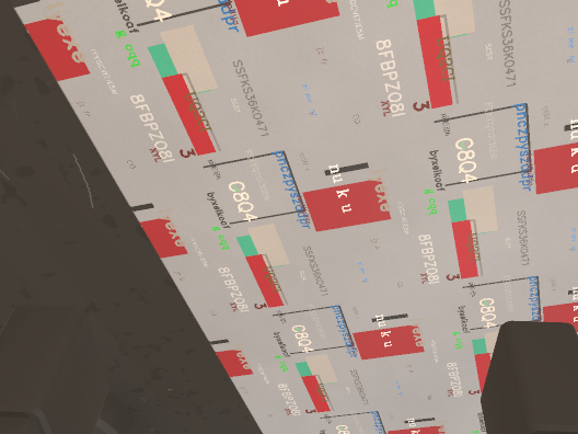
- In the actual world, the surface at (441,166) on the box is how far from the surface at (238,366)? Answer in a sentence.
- That's roughly 119 millimeters.
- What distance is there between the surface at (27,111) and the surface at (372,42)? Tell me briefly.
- Roughly 149 millimeters.
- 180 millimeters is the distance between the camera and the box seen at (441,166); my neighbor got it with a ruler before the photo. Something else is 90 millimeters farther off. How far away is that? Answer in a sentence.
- That would be 270 millimeters.
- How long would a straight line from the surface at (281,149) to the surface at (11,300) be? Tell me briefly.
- 198 millimeters
